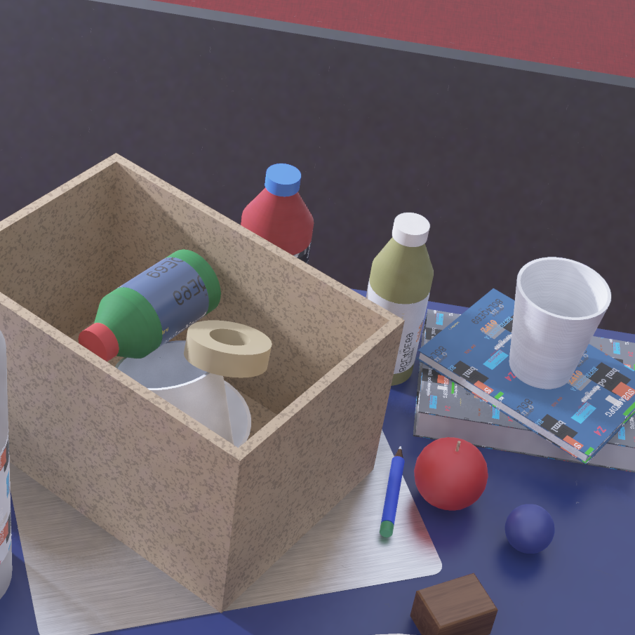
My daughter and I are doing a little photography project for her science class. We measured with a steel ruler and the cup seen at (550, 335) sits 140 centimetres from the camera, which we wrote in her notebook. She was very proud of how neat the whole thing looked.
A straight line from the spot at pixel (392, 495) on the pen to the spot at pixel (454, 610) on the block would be 15.3 centimetres long.
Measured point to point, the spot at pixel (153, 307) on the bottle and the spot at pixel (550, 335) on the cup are 37.6 centimetres apart.
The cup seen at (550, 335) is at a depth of 140 centimetres.
